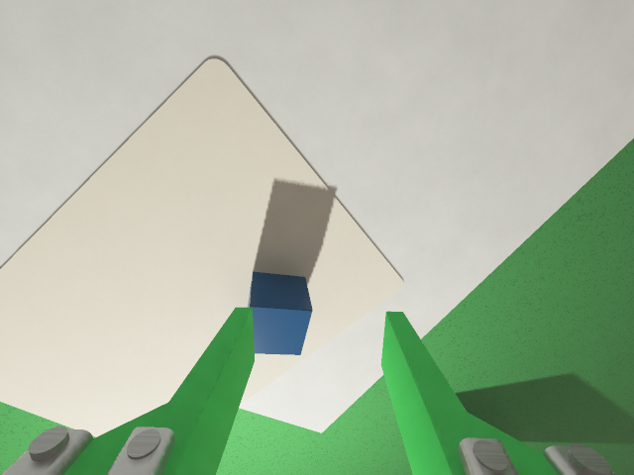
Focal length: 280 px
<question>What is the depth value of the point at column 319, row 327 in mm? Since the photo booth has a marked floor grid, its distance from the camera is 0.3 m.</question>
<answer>300 mm</answer>
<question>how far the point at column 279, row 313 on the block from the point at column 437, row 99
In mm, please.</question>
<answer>~210 mm</answer>
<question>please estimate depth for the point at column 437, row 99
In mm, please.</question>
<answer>~220 mm</answer>
